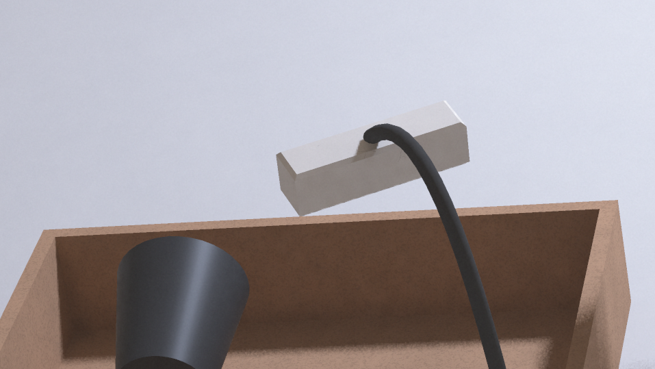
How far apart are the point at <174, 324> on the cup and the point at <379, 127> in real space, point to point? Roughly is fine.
About 0.5 metres apart.
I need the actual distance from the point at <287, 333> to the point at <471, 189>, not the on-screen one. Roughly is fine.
They're about 0.2 metres apart.
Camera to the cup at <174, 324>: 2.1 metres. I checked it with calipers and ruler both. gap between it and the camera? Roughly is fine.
According to the information above, 2.1 metres.
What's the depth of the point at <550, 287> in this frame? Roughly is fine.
That's 2.2 metres.
